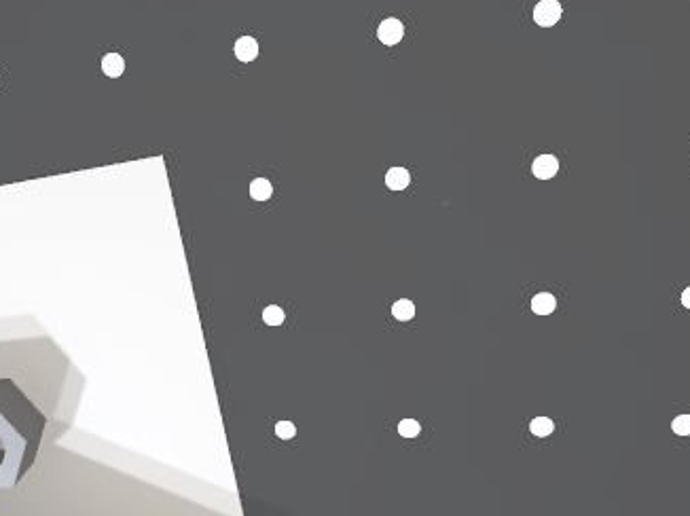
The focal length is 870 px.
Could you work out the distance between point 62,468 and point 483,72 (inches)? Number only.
7.2
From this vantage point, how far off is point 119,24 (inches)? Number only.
9.5
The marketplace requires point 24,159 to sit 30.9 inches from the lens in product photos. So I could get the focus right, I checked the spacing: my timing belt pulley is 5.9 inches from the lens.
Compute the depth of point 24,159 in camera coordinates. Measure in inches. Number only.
10
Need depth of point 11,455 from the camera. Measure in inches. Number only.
10.4
